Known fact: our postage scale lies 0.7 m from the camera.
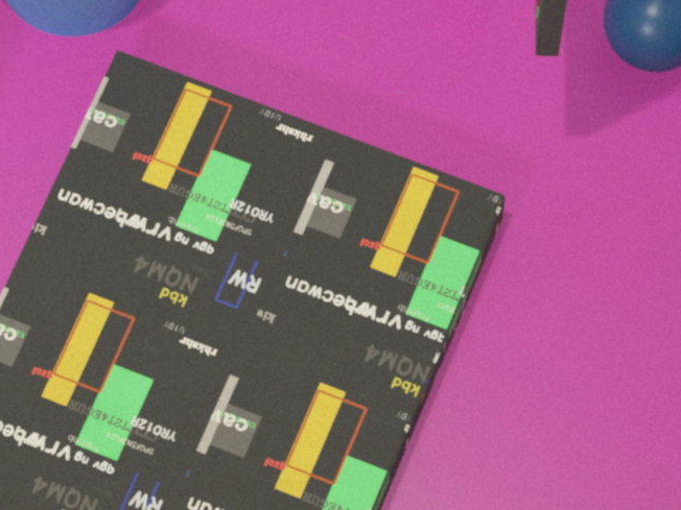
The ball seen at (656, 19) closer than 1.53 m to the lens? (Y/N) Y.
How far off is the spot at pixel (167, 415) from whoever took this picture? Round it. 1.16 m.
